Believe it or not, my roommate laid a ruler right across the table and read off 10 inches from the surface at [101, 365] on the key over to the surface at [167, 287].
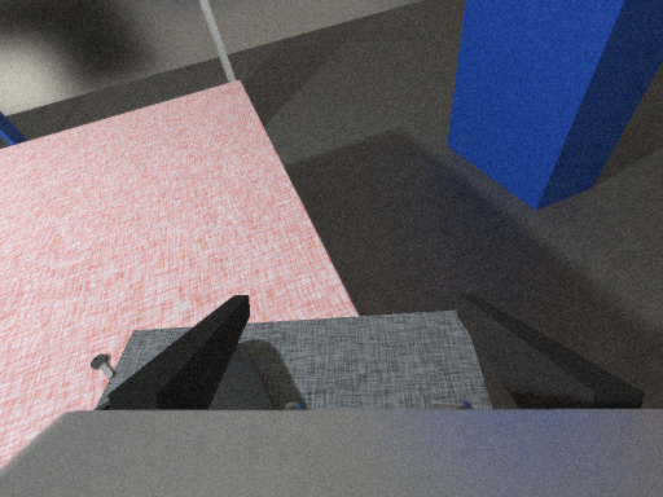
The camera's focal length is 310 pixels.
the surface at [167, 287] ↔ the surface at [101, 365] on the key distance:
10 inches
